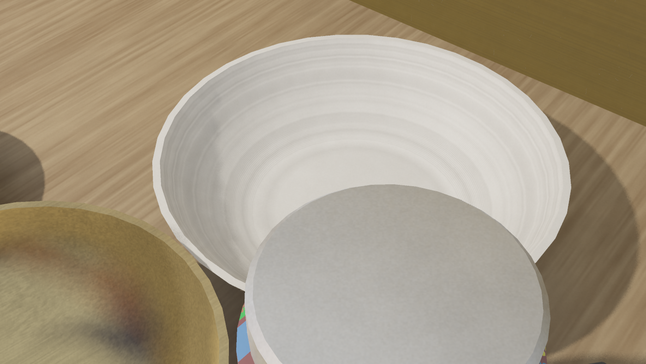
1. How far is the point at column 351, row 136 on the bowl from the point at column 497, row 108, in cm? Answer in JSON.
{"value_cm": 7}
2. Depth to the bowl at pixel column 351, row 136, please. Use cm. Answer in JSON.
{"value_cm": 37}
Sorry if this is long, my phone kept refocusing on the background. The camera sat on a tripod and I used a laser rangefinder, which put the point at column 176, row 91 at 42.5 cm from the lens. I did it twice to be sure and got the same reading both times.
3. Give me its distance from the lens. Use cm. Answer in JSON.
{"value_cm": 42.5}
